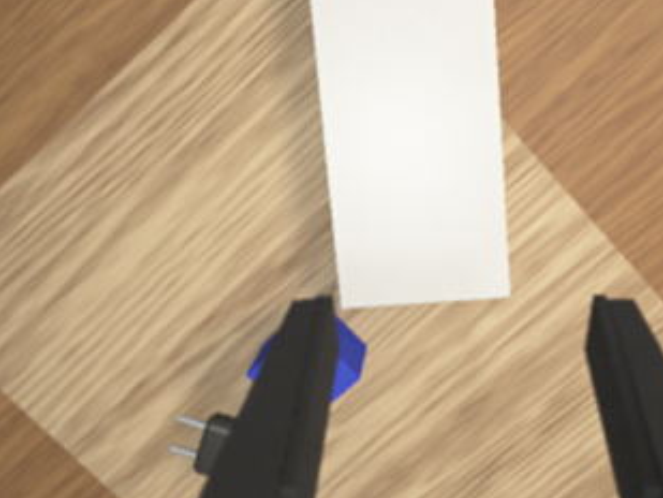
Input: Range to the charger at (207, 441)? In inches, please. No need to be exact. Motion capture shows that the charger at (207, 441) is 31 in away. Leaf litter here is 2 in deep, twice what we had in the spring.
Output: 31 in
